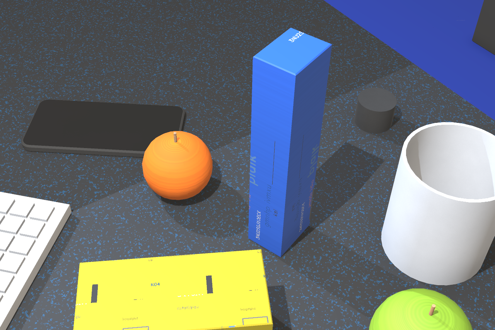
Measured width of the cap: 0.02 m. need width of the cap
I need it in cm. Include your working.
True size: about 2.0 cm (your figure)
Answer: 2.0 cm
